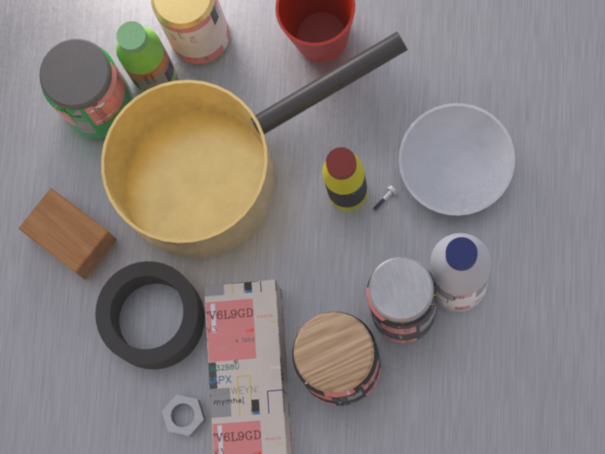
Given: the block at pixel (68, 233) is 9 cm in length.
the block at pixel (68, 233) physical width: 6 cm
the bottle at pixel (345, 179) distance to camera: 154 cm
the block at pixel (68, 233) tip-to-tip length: 9 cm
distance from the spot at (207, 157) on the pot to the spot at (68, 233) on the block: 18 cm
